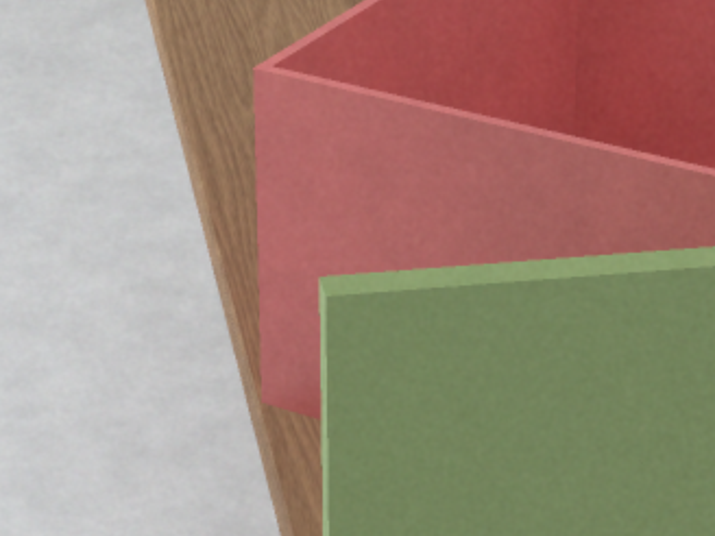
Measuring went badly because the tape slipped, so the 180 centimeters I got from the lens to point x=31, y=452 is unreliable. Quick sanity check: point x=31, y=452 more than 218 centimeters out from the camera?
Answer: yes
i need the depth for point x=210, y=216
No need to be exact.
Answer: 205 centimeters
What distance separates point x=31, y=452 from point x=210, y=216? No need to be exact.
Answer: 117 centimeters
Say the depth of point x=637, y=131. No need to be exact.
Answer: 206 centimeters
